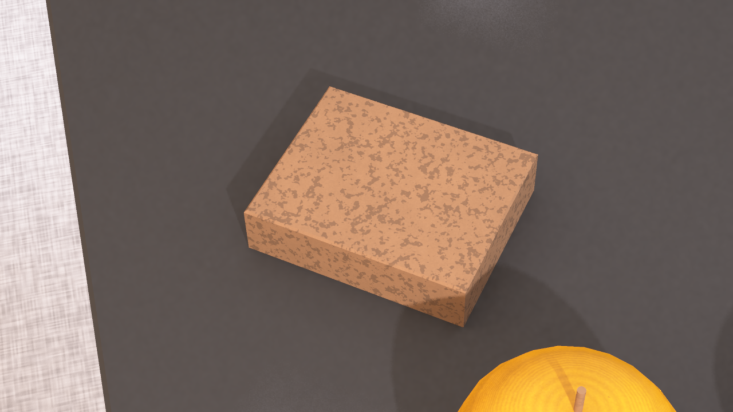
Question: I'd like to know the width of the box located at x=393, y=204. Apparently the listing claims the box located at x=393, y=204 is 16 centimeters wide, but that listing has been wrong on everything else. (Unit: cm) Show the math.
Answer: Distance ≈ 48.8 cm
Edges: (281, 159), (506, 243)
Span in pixels = √((506 − 281)² + (243 − 159)²) = 240 px
Focal length ≈ 1350 px
True span = distance × span in pixels ÷ focal length = 48.8 × 240 ÷ 1350 = 8.7 cm
